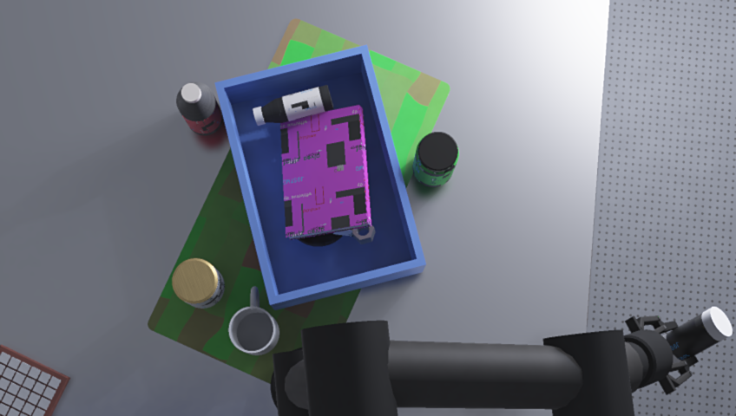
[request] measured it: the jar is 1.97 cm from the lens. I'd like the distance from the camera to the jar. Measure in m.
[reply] Roughly 1.97m. The 1.97 cm figure must have the wrong number or unit.
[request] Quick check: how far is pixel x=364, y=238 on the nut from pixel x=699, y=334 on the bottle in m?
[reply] Roughly 0.57m.
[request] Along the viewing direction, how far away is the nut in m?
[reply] The camera is 1.99m from the nut.
